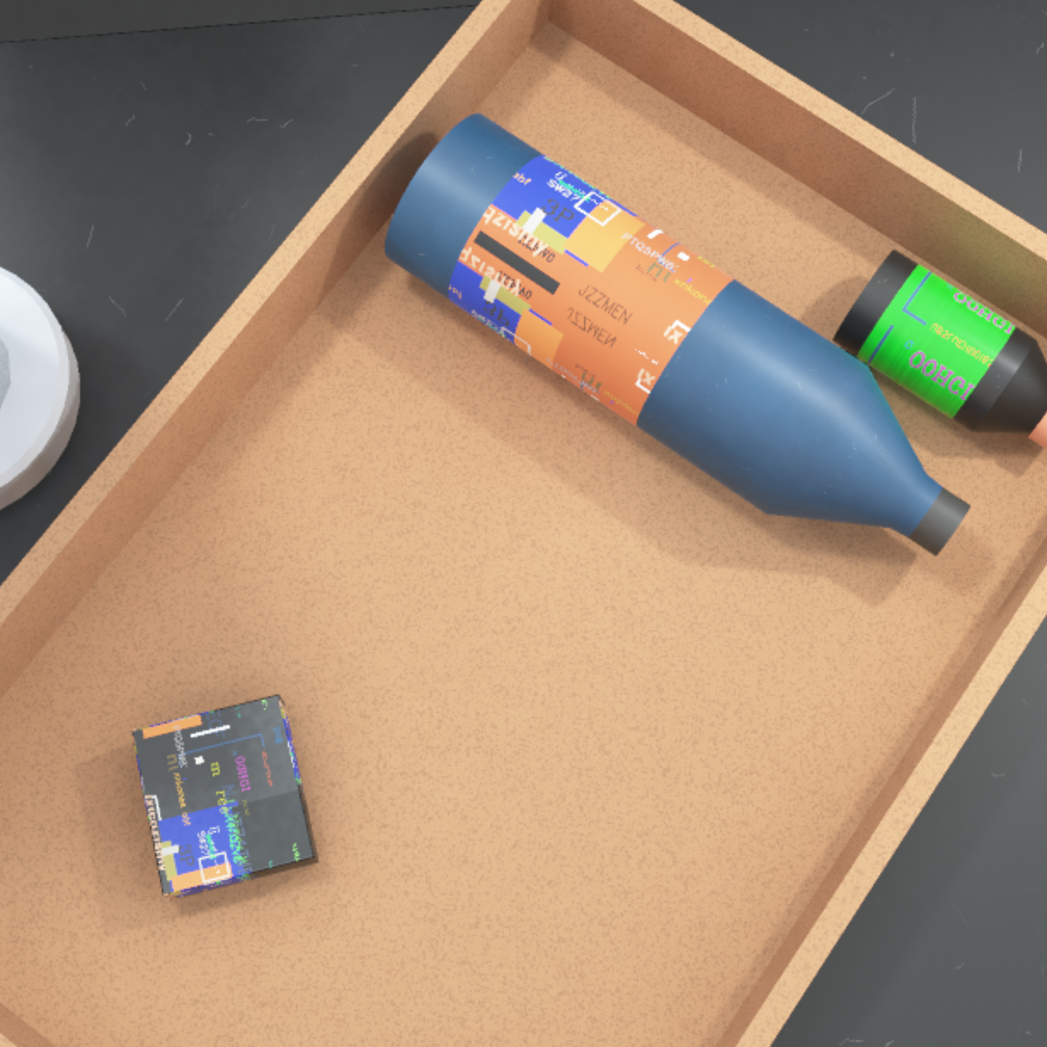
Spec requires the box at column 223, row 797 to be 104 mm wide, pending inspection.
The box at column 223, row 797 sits 875 mm from the camera.
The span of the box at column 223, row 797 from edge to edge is 72 mm.
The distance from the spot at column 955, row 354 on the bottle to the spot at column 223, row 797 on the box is 415 mm.
